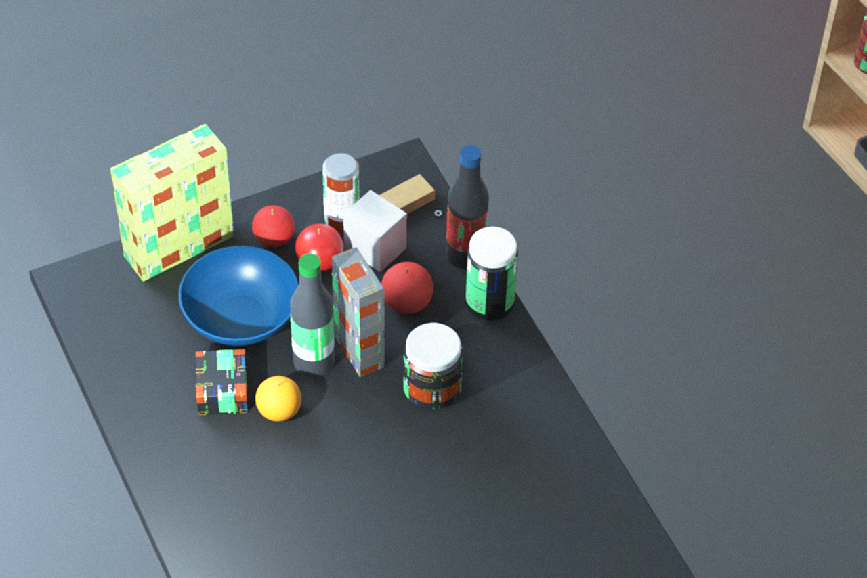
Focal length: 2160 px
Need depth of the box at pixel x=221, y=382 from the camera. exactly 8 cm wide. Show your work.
Physical size = 8.0 cm (given)
Edges: (196, 383), (246, 381)
Size in the image = √((246 − 196)² + (383 − 381)²) = 50 px
Depth = focal length × physical size / size in the image = 2160 × 8.0 / 50 = 345.6 cm
